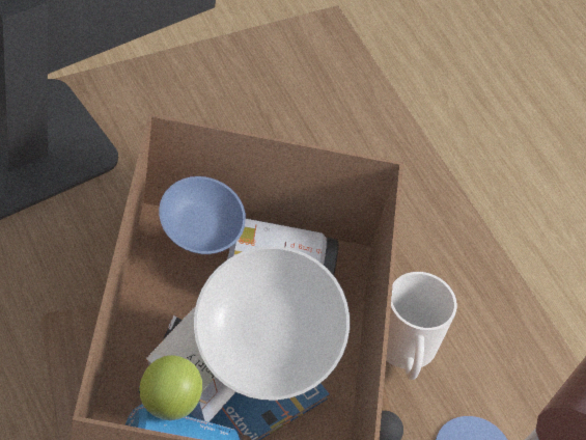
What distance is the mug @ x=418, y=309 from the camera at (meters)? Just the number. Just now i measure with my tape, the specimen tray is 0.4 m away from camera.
1.6
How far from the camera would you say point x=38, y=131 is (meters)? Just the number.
1.6
